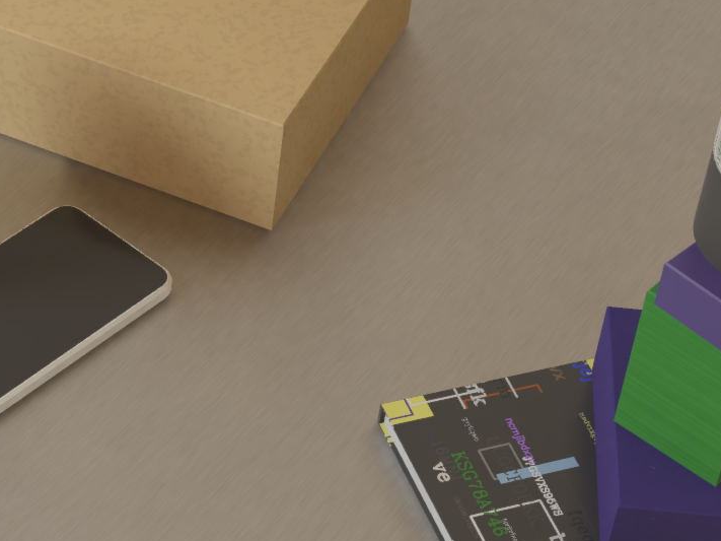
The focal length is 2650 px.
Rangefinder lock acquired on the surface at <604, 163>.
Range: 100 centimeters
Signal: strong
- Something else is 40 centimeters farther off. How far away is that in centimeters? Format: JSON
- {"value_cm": 140}
